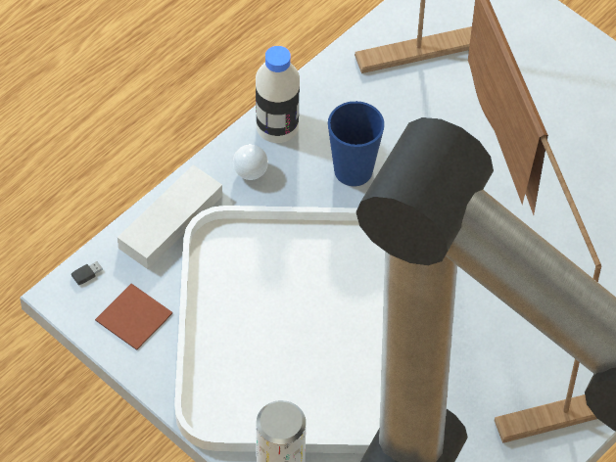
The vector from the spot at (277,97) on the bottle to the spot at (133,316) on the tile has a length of 0.31 m.
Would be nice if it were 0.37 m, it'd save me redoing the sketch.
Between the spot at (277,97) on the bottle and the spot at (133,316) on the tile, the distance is 0.31 m.
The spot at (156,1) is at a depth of 3.74 m.
